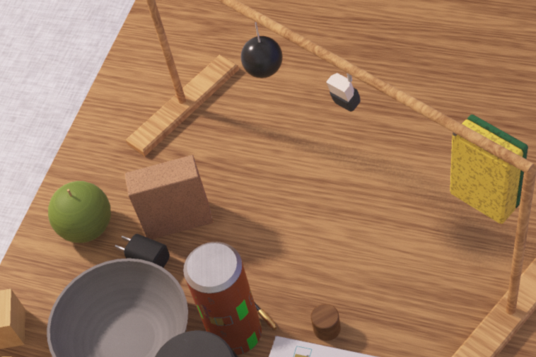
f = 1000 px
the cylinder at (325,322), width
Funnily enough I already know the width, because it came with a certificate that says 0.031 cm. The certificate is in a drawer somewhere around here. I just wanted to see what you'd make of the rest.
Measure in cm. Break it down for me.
0.031 cm can't be right, so I'll go by the picture.
Depth ~ 95.7 cm
Edge pixels: (312, 324), (339, 320)
Apparent size = sqrt((339 - 312)**2 + (324 - 320)**2) = 27 px
Actual size = depth * apparent size / focal length = 95.7 * 27 / 1000 = 2.6 cm
